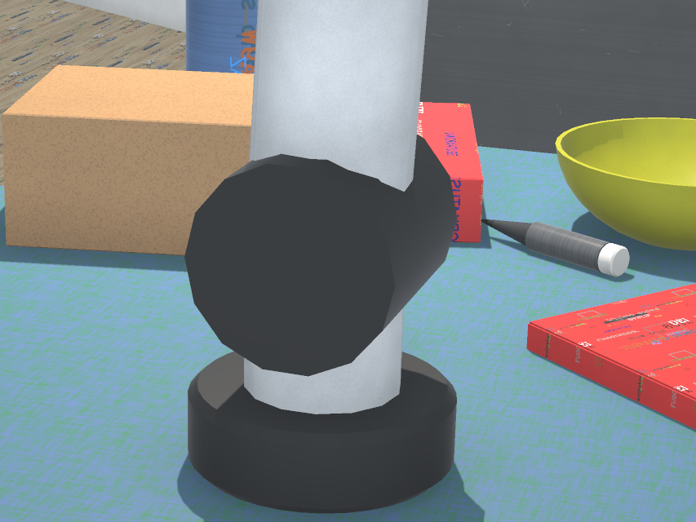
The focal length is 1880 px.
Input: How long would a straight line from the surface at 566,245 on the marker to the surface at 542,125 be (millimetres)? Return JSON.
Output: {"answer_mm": 455}
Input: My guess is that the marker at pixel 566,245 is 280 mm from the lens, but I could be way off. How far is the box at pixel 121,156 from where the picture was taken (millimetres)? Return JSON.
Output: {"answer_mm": 1053}
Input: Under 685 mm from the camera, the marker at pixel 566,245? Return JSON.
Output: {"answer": false}
